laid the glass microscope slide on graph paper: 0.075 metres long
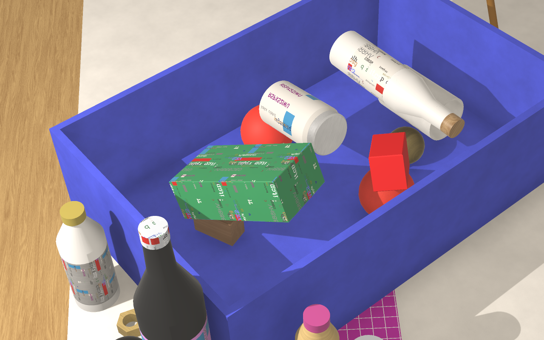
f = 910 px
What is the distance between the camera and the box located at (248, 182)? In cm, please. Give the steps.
Actual size ~ 20.6 cm
Edge pixels: (171, 186), (324, 181)
Size in the image = sqrt((324 - 171)**2 + (186 - 181)**2) = 153 px
Distance from the camera = focal length * actual size / size in the image = 910 * 20.6 / 153 = 122.5 cm
